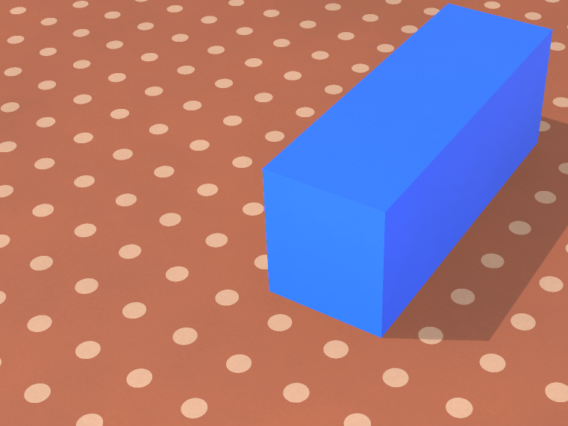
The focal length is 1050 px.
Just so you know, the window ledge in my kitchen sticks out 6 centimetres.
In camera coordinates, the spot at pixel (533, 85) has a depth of 28 centimetres.
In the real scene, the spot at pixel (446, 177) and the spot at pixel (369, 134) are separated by 2 centimetres, point to point.
